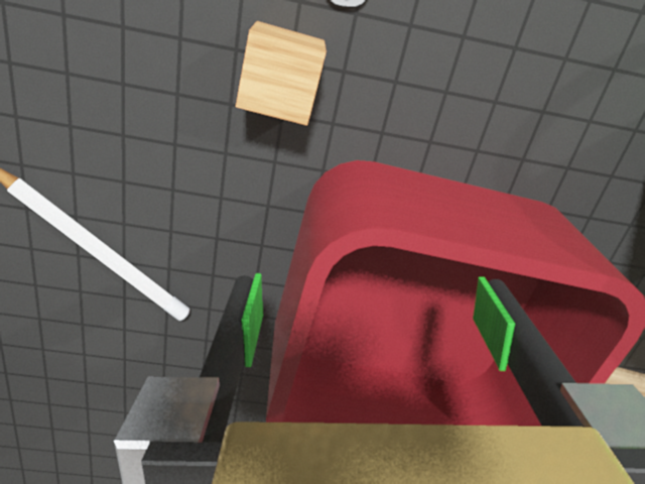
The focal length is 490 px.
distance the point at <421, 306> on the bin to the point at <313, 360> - 2.8 inches
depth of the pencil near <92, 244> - 9.4 inches
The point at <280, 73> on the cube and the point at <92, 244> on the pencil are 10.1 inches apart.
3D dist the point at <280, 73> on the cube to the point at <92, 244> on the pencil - 10.1 inches
